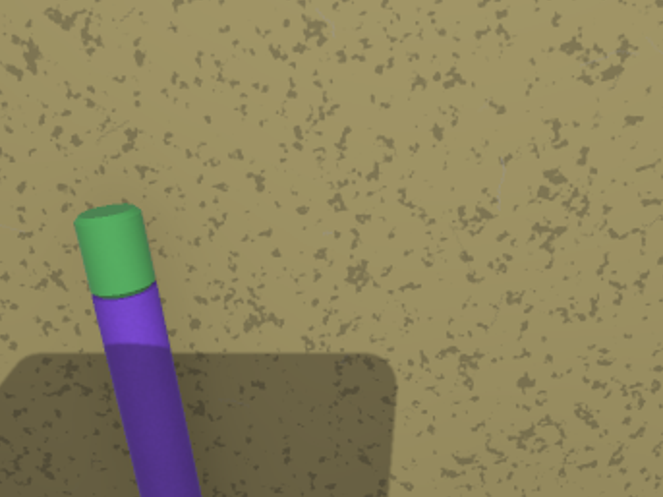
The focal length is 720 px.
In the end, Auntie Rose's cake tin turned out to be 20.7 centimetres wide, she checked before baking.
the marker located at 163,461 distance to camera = 13.3 centimetres.
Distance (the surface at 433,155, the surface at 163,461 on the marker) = 7.5 centimetres.
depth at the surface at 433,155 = 12.8 centimetres.
